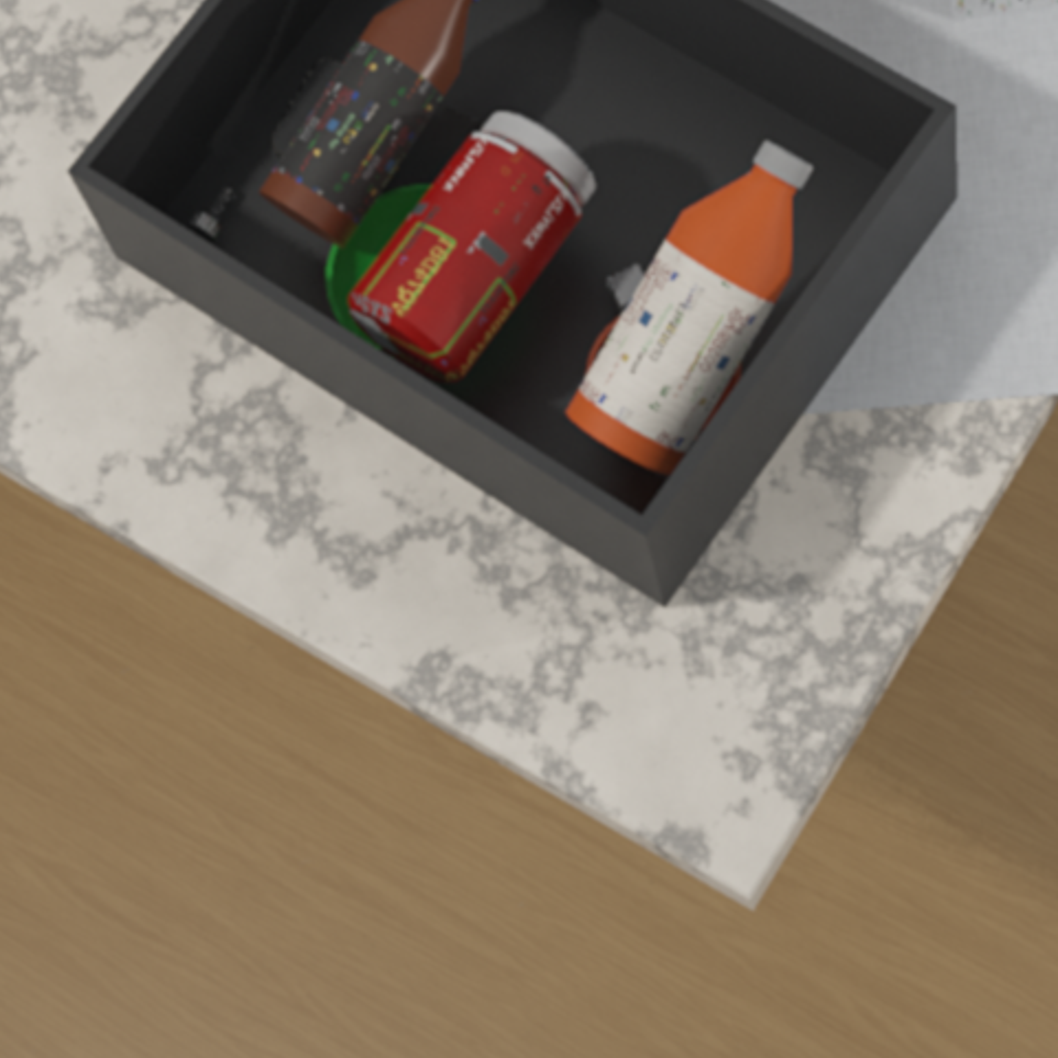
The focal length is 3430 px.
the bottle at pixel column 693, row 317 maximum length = 0.19 metres.
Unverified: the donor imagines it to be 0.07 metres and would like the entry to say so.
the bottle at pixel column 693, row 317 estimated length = 0.19 metres.
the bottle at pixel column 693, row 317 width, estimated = 0.07 metres.
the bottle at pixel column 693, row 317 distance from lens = 1.85 metres.
